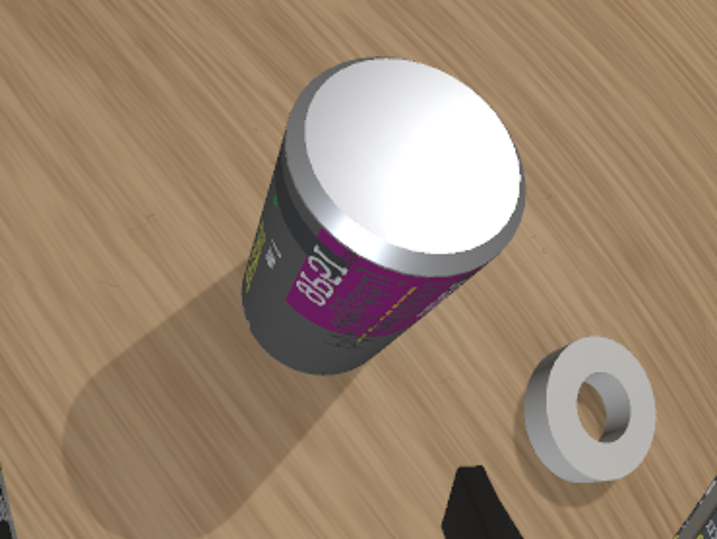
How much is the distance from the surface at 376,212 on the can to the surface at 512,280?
Straight line: 167 mm.
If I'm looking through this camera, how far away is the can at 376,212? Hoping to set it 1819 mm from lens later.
The camera is 148 mm from the can at 376,212.
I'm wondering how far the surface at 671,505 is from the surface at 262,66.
I get 302 mm.
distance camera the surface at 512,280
Looks like 299 mm.
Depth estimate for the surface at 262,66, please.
306 mm from the camera.
